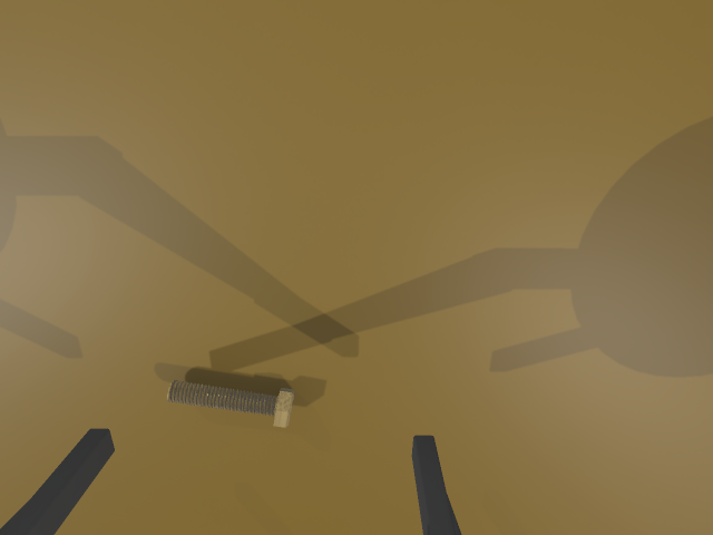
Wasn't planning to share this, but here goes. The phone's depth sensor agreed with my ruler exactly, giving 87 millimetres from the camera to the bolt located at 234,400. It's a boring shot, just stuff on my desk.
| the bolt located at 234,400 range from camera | 87 millimetres. |
